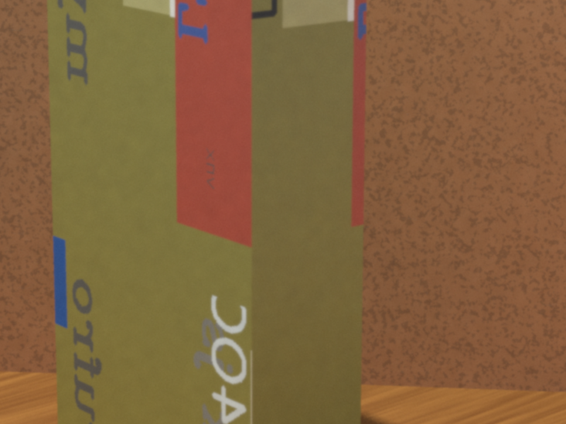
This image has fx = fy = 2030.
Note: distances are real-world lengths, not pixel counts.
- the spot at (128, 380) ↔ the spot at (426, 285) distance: 11.3 cm
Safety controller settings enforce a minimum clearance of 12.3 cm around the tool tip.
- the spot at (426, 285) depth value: 61.7 cm
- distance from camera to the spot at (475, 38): 59.7 cm
